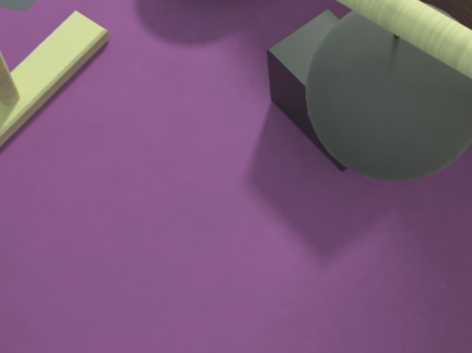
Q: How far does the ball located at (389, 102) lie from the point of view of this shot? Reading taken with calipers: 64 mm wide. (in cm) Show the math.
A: Physical span = 6.4 cm, as given
Opposite edges: (309, 65), (462, 153)
Span in the image = √((462 - 309)² + (153 - 65)²) = 177 px
Focal length ≈ 1080 px
Depth = focal length · physical span / span in the image = 1080 · 6.4 / 177 = 39.1 cm
